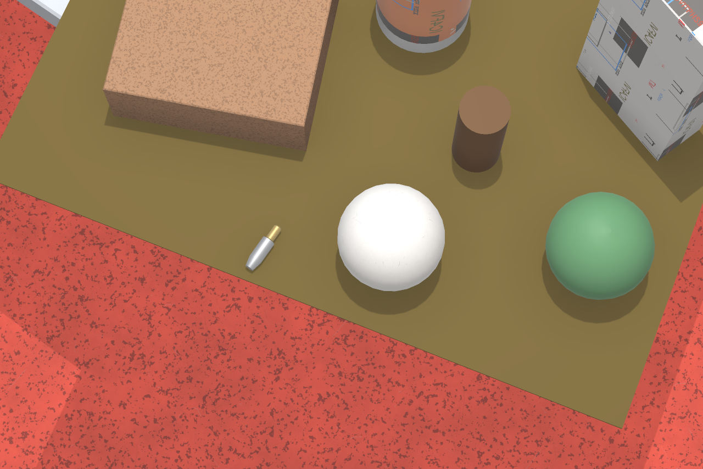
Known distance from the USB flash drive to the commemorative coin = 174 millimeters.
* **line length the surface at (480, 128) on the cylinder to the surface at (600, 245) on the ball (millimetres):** 101
